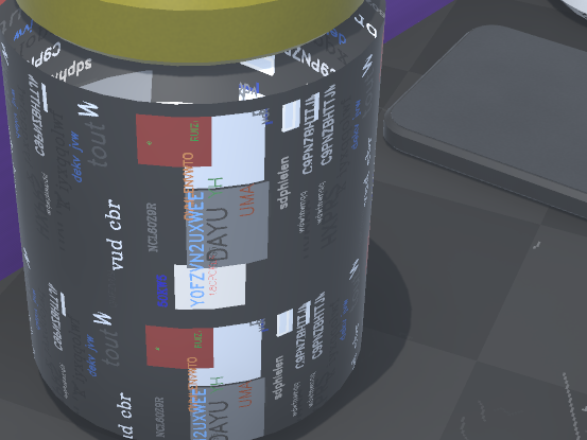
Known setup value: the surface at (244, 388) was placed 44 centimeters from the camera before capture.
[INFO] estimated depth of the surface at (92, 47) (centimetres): 37.4
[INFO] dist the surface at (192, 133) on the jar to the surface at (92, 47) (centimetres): 3.4
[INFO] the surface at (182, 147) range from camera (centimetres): 38.2
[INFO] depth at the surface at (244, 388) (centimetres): 44
